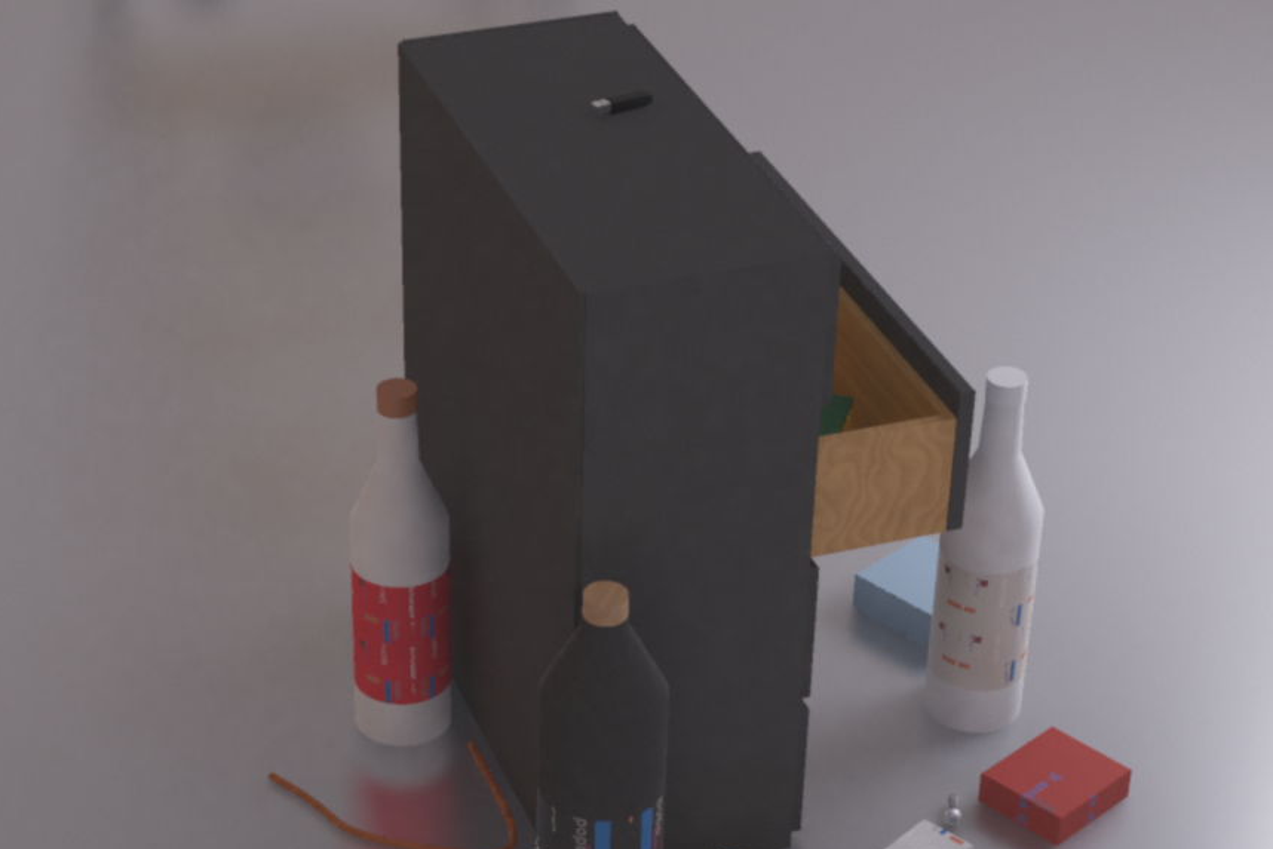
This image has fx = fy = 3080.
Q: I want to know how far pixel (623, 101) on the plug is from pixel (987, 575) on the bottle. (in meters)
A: 0.46
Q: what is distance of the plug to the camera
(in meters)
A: 2.18
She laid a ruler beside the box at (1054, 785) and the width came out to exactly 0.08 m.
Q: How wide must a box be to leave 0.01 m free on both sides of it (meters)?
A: 0.1
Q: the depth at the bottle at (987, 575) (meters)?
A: 2.24
